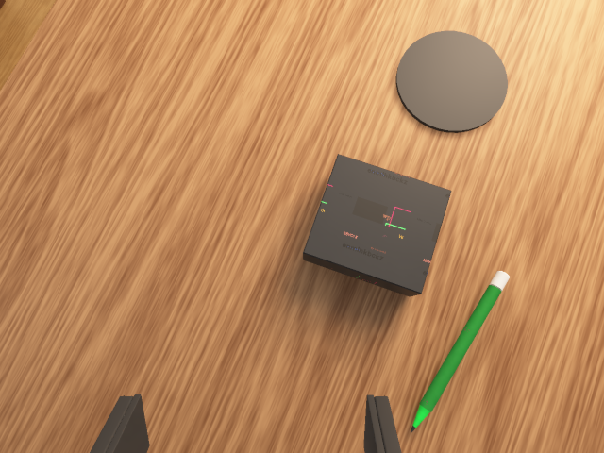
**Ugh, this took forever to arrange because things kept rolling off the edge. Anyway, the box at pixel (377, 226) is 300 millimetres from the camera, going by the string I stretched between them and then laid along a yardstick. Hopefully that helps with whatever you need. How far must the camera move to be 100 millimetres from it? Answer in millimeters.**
200 millimetres

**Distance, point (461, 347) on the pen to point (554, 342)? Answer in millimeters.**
~70 millimetres

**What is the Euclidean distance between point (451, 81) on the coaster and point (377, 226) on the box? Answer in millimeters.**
~146 millimetres

